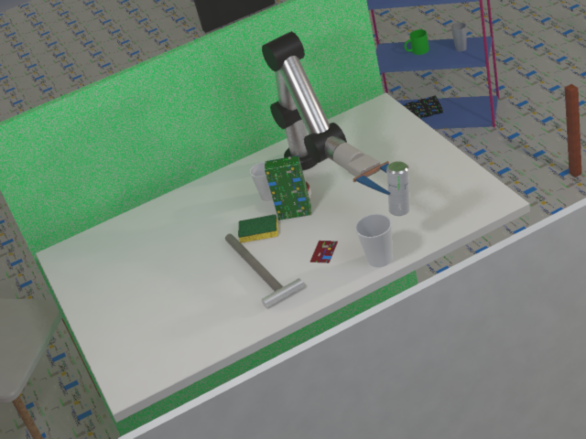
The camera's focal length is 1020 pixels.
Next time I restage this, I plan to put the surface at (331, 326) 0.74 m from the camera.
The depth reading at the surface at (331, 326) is 3.67 m.
